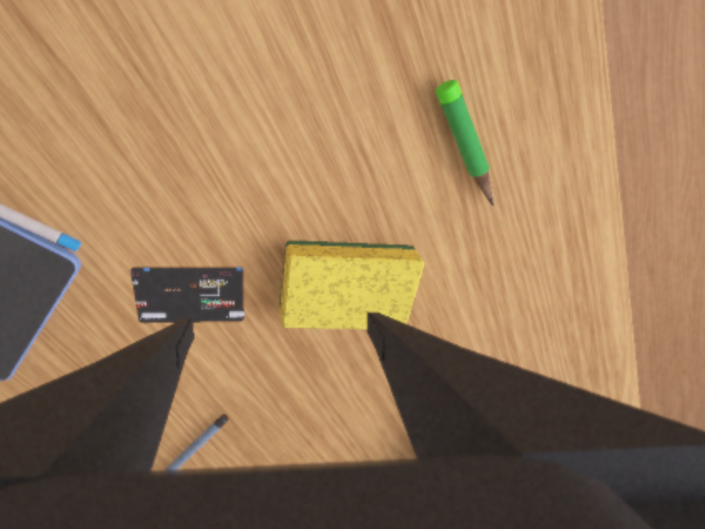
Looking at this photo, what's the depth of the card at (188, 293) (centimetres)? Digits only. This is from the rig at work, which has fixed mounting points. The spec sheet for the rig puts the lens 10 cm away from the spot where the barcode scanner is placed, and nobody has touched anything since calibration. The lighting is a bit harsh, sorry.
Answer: 32.2
